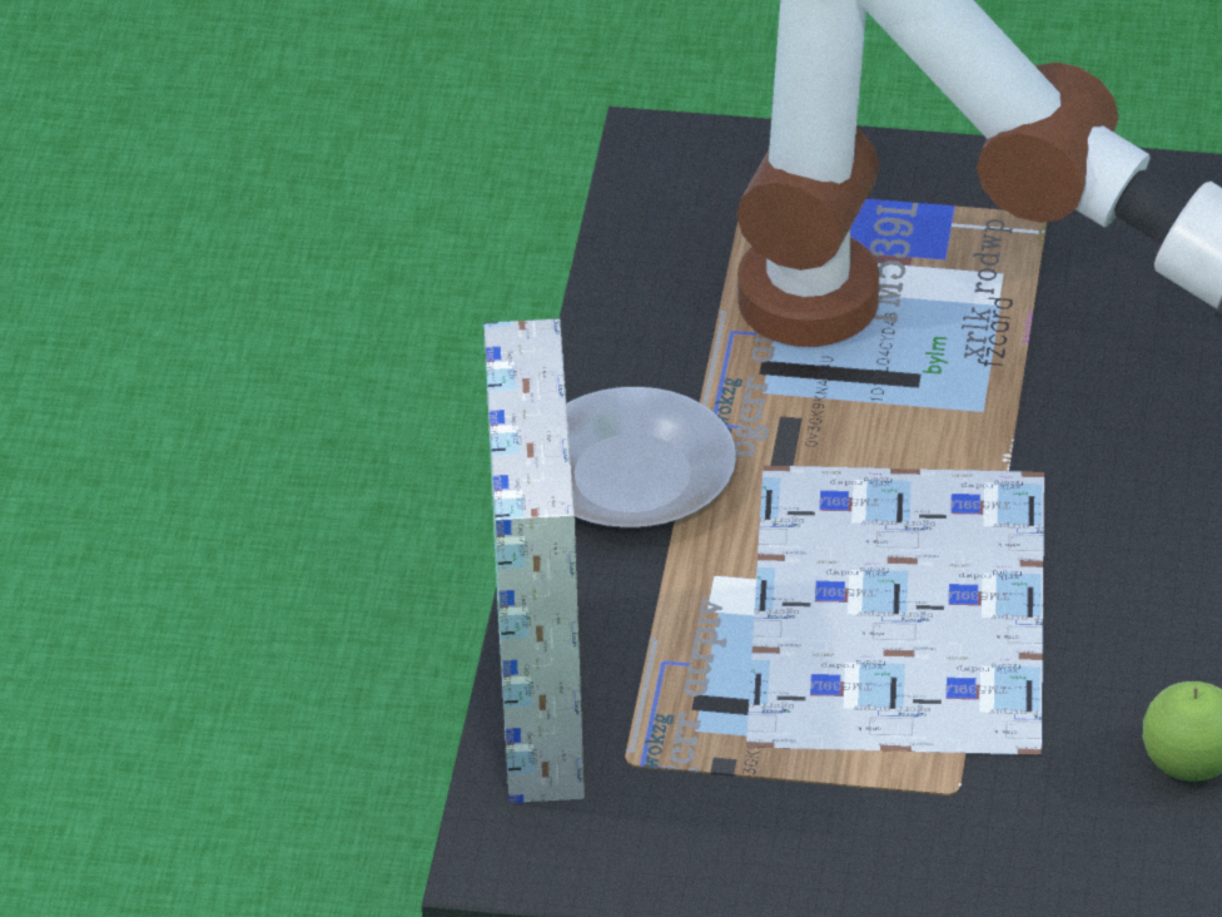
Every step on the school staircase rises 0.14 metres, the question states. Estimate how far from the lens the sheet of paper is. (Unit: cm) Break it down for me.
Physical size ≈ 21.0 cm
Edges: (754, 606), (1042, 613)
Size in the image = sqrt((1042 - 754)^2 + (613 - 606)^2) = 288 px
Focal length ≈ 6070 px
Distance = focal length * physical size / size in the image = 6070 * 21.0 / 288 = 442.6 cm
